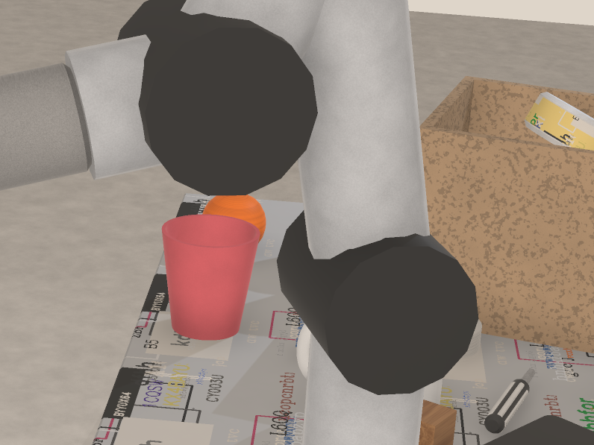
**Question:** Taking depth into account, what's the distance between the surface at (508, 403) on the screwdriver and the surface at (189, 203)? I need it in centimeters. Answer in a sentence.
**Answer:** The surface at (508, 403) on the screwdriver and the surface at (189, 203) are 53 cm apart.

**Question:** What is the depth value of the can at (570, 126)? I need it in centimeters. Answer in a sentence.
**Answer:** The distance between the lens and the can at (570, 126) is 140 cm.

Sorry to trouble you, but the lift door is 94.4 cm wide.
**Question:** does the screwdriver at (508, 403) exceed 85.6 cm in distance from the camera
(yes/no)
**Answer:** Yes.

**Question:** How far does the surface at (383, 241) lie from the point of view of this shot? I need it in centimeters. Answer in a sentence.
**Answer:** The distance from the camera to the surface at (383, 241) is 88.3 cm.

